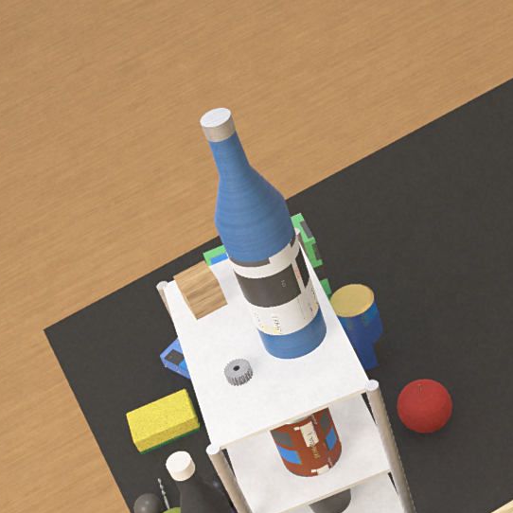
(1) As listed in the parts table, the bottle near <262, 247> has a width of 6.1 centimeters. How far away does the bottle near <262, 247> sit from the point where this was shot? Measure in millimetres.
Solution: 842 mm
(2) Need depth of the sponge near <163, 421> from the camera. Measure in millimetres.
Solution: 1242 mm
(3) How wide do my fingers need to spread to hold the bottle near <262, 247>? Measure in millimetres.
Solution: 61 mm
